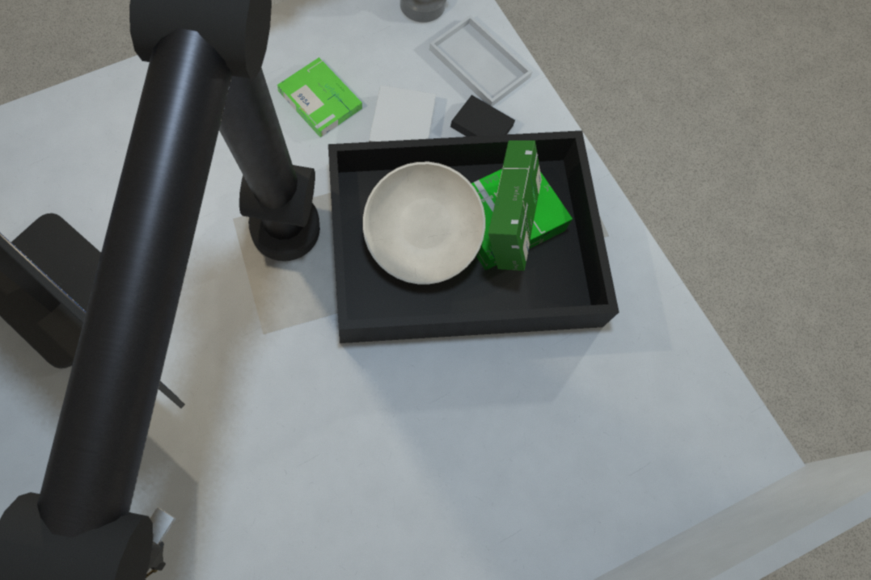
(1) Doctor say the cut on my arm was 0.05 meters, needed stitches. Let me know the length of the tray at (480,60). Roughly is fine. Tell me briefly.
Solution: I'd say 0.16 meters.
